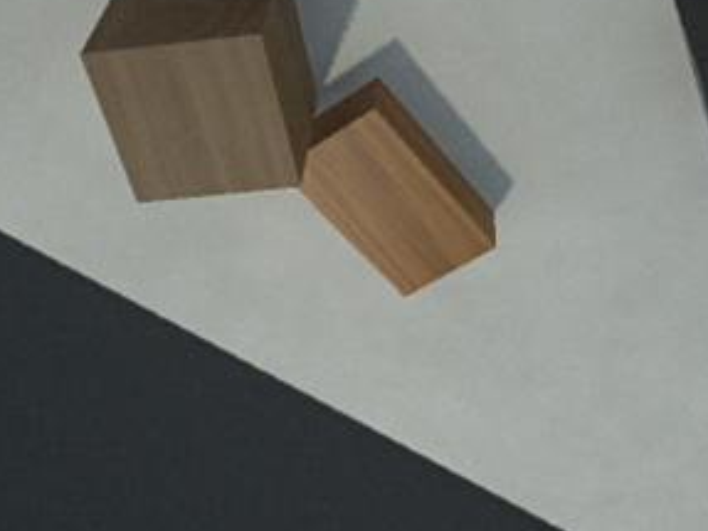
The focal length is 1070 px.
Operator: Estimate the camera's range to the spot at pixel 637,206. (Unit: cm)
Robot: The z-distance from the camera to the spot at pixel 637,206 is 33 centimetres.
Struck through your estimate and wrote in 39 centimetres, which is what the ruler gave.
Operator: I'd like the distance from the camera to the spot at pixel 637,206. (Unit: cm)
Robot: The camera sees the spot at pixel 637,206 at a depth of 39 centimetres.
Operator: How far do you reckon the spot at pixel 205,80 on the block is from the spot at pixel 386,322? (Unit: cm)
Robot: As the crow flies, the spot at pixel 205,80 on the block to the spot at pixel 386,322 is 16 centimetres.
